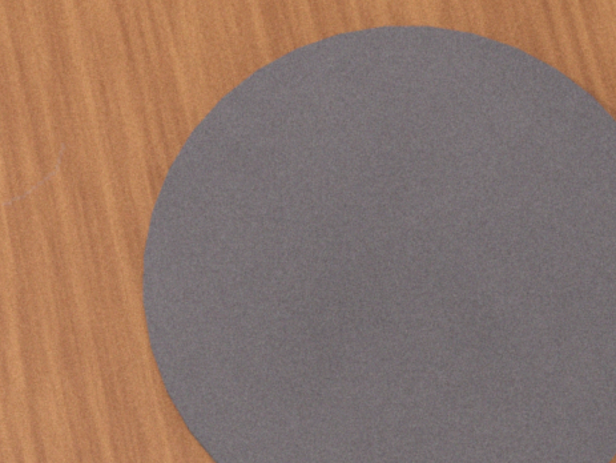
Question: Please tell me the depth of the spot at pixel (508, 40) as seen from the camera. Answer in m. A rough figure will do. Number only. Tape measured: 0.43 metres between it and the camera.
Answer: 0.43

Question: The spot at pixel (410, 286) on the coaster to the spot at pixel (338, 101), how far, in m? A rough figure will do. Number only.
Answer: 0.04

